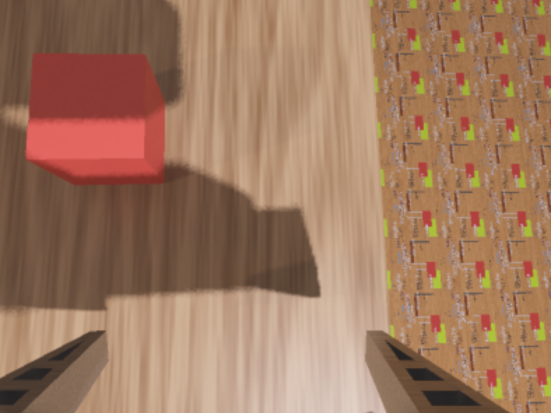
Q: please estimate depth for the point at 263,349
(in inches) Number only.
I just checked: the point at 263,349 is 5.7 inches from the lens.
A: 5.7
